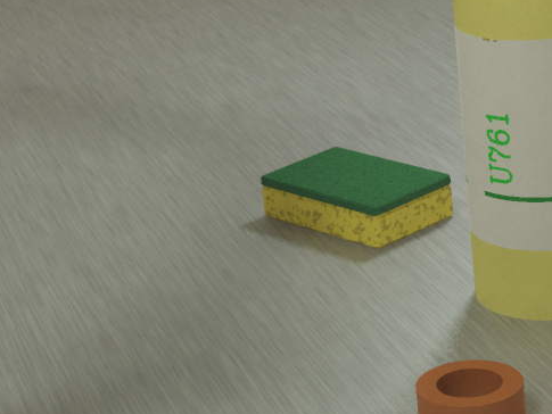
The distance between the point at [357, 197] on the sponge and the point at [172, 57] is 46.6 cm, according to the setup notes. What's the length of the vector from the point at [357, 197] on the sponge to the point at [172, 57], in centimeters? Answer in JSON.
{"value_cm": 46.6}

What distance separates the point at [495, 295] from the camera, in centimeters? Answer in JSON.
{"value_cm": 108.4}

